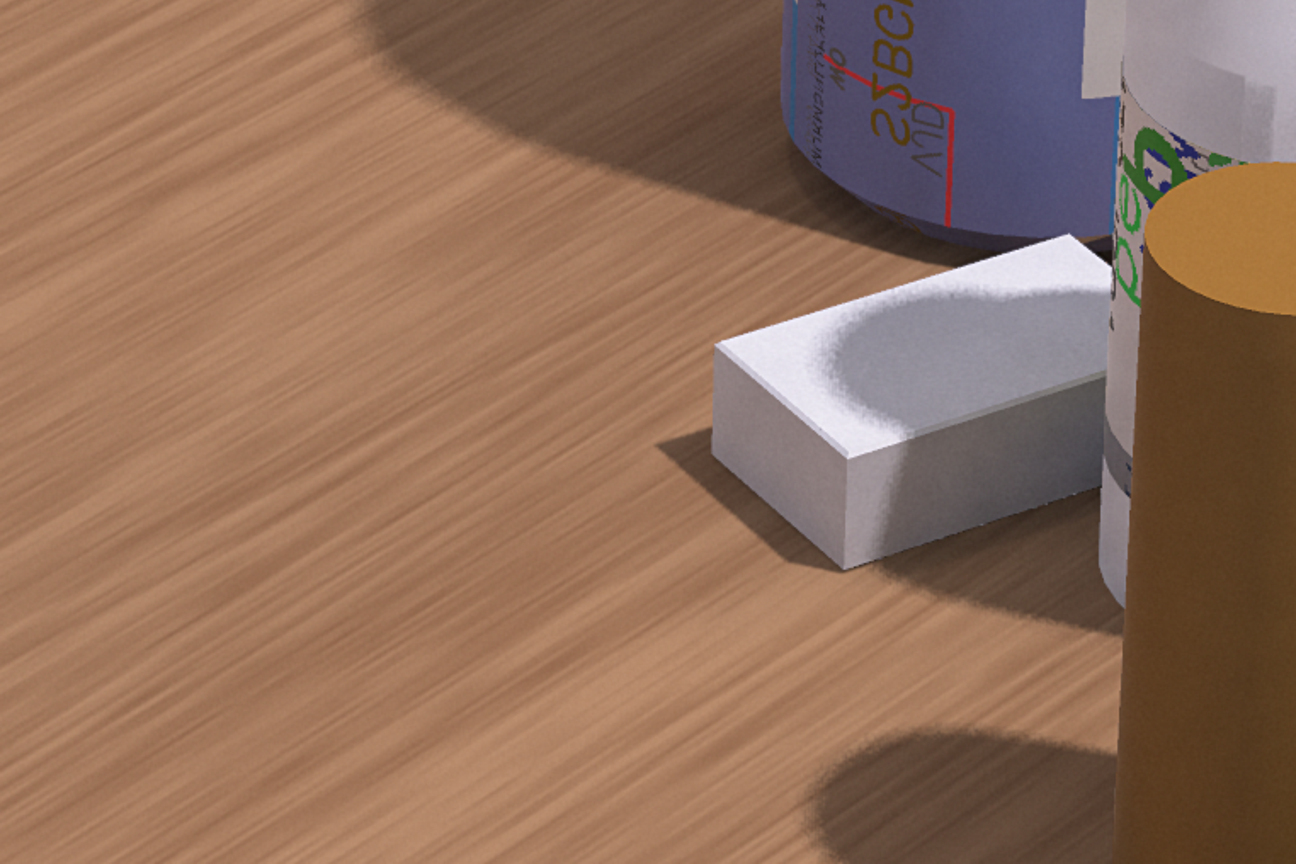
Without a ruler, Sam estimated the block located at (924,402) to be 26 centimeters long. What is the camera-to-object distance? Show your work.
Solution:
True span ≈ 4.5 cm
Edges: (732, 471), (1106, 355)
Span in pixels = sqrt((1106 - 732)^2 + (471 - 355)^2) = 392 px
Focal length ≈ 8190 px
Distance from the camera = focal length * true span / span in pixels = 8190 * 4.5 / 392 = 94.0 cm
